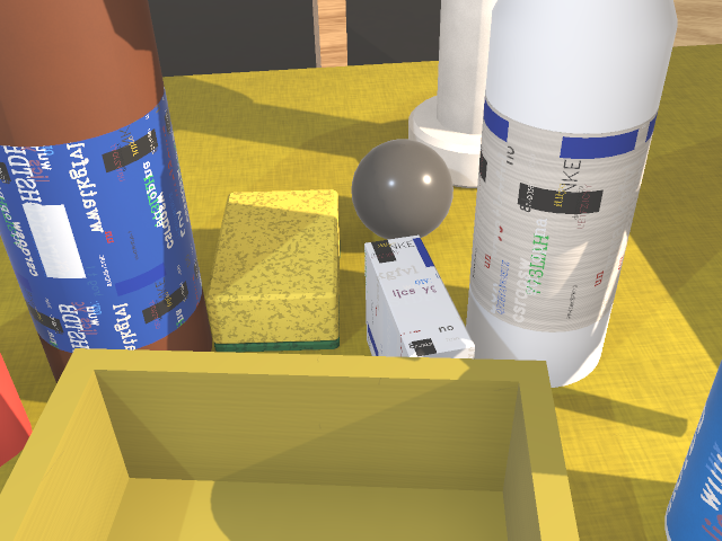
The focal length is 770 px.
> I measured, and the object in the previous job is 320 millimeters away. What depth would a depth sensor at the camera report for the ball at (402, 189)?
Around 471 millimeters
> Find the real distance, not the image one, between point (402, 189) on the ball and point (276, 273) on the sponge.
Around 99 millimeters
